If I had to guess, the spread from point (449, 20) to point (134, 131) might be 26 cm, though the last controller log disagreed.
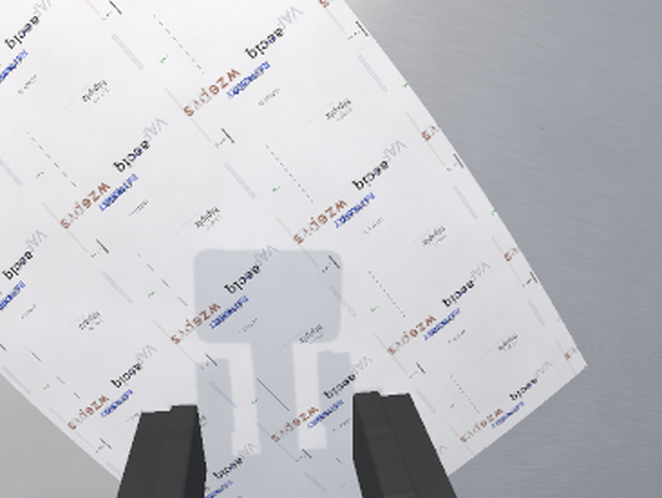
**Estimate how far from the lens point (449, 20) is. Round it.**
23 cm

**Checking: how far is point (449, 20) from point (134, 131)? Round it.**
13 cm

